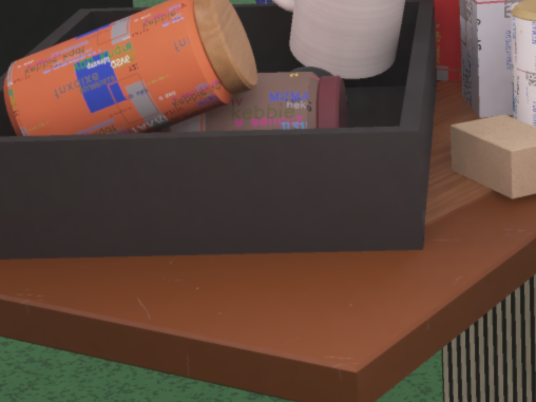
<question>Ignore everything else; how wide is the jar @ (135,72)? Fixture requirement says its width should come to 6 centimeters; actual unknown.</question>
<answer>7.2 centimeters</answer>
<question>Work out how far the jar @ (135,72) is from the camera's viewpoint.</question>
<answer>96.7 centimeters</answer>
